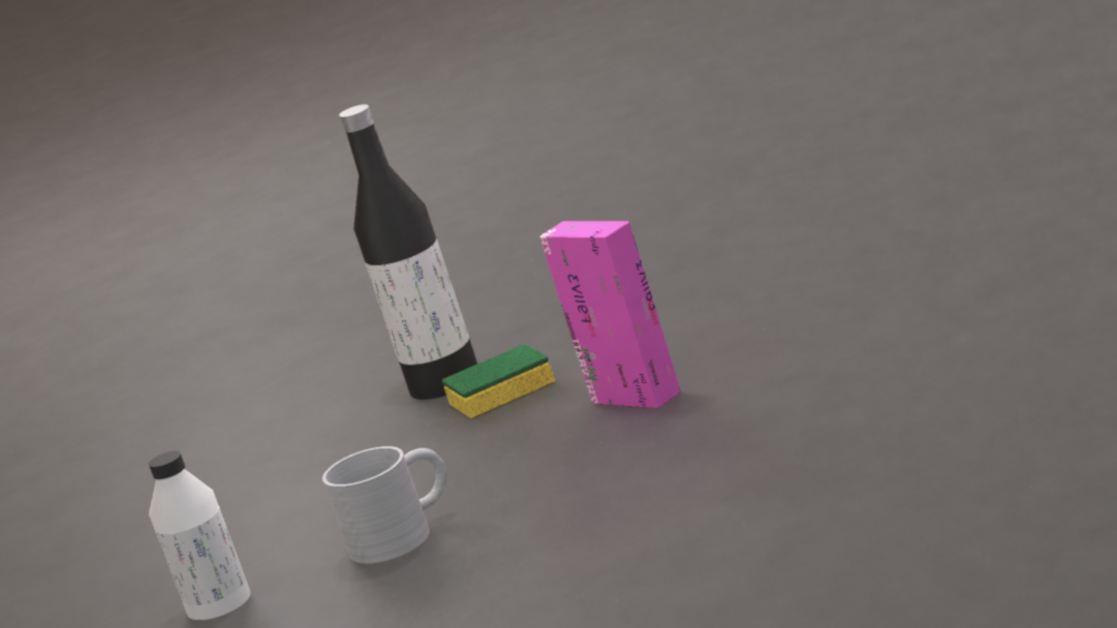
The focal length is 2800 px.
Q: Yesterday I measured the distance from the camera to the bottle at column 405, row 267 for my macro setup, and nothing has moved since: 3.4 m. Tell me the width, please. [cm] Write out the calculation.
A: Depth ≈ 340.0 cm (given)
Edges: (364, 262), (436, 239)
Size in pixels = sqrt((436 - 364)^2 + (262 - 239)^2) = 76 px
True size = depth * size in pixels / focal length = 340.0 * 76 / 2800 = 9.2 cm
